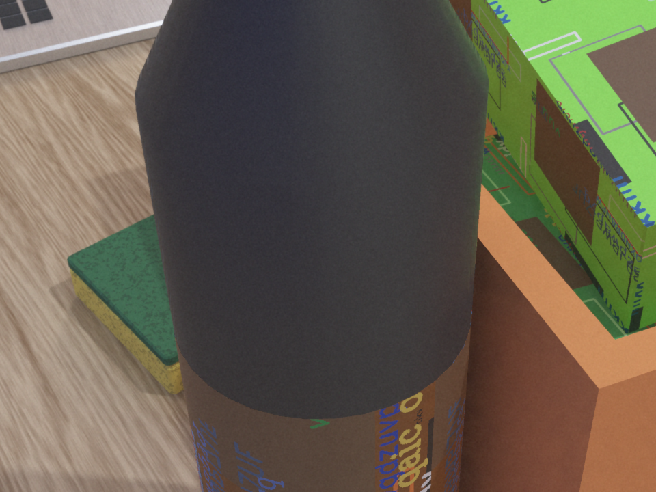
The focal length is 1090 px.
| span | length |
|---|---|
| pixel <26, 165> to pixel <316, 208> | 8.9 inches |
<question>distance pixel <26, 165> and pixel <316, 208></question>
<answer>8.9 inches</answer>
